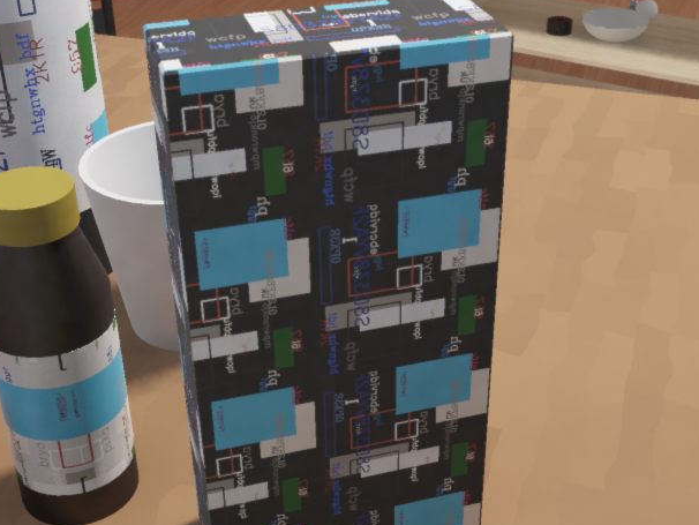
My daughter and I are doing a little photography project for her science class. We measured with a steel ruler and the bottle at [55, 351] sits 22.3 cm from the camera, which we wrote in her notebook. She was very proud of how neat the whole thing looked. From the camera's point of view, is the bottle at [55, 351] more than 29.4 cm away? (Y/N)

N.

